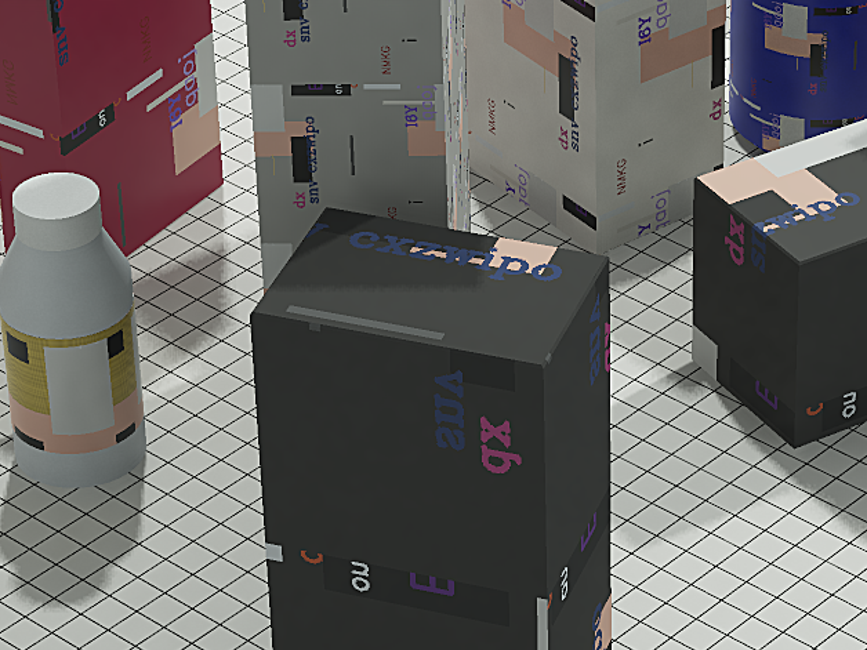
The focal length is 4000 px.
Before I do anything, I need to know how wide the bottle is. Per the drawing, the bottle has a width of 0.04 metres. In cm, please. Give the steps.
Physical size ≈ 4.0 cm (your figure)
So the width is 4.0 cm.
